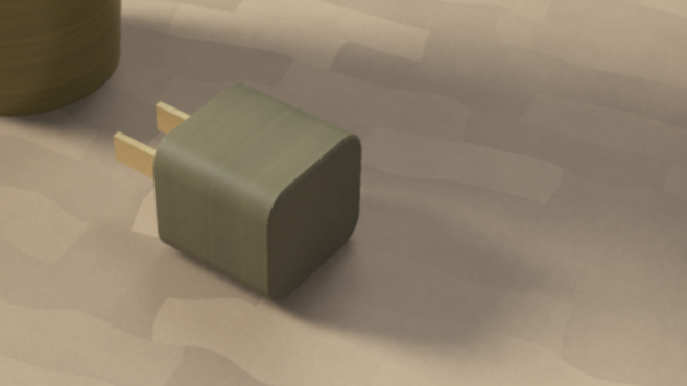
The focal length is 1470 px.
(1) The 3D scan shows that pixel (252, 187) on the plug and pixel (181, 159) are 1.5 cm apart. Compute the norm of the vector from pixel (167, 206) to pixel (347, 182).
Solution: 3.2 cm.
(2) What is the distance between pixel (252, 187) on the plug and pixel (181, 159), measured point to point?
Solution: 1.5 cm.
